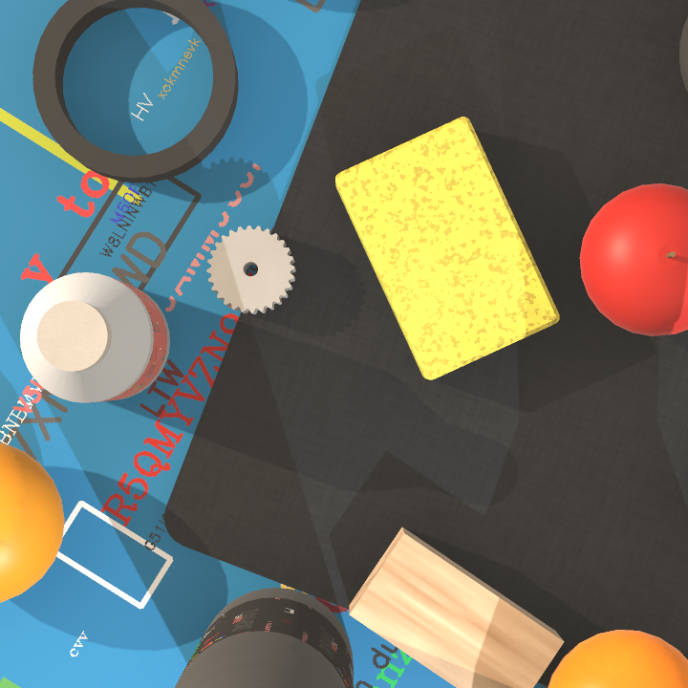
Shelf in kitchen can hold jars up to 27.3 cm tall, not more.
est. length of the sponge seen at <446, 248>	10.7 cm
